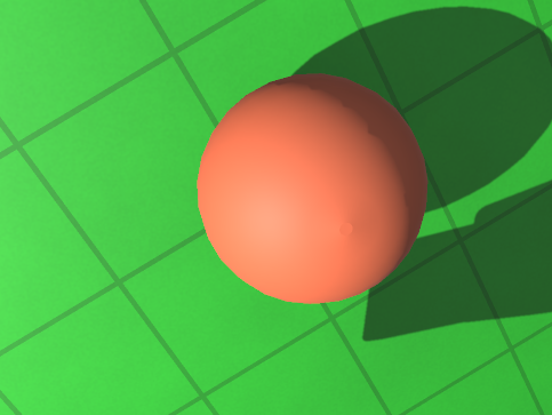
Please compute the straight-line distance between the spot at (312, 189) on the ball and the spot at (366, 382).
8.1 centimeters
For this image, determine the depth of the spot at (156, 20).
14.2 centimeters
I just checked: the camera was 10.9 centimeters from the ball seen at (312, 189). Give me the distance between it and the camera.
10.9 centimeters
